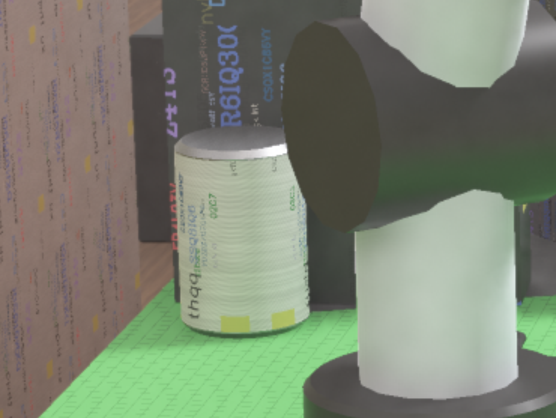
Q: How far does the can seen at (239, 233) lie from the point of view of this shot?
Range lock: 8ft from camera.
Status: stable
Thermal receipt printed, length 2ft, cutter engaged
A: 8ft
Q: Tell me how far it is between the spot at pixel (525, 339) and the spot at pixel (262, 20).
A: 1ft
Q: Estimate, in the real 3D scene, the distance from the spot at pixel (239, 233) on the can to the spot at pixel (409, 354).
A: 1ft
